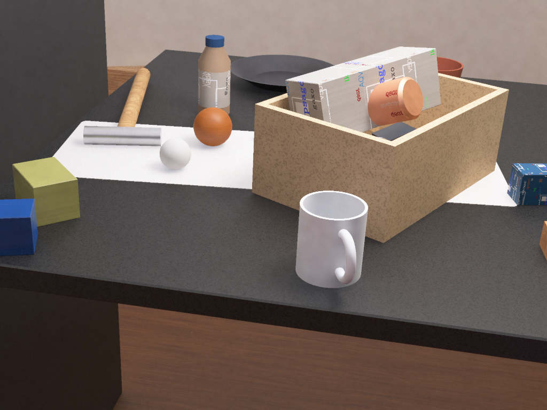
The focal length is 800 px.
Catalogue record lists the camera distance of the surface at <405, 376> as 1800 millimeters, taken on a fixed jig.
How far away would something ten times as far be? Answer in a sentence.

That comes to 18000 millimeters.

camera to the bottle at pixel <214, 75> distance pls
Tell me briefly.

1032 millimeters from the camera.

